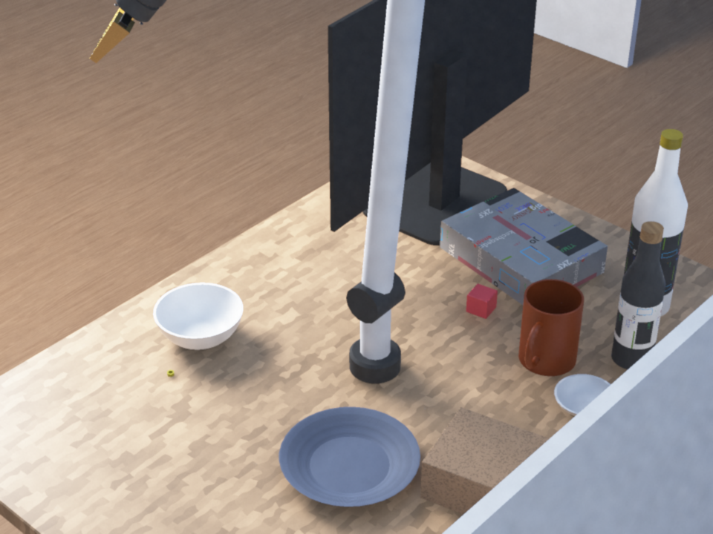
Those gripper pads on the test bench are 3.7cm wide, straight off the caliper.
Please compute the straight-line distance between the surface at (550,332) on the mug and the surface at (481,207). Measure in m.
Just about 0.36 m.

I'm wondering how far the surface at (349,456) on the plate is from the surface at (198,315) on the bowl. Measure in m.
Roughly 0.37 m.

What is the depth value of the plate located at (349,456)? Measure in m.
Looks like 1.81 m.

